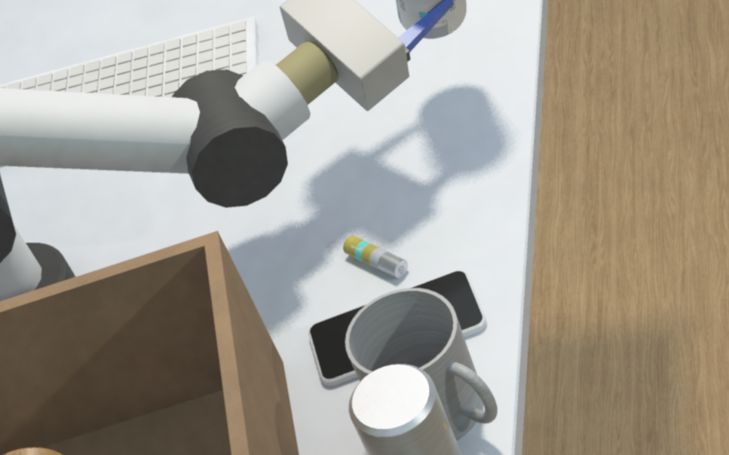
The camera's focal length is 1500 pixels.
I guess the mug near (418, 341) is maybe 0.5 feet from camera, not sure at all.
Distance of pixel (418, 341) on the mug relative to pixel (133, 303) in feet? 0.8
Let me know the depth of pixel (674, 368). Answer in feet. 7.7
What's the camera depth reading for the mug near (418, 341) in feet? 4.1
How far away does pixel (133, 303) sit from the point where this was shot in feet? 4
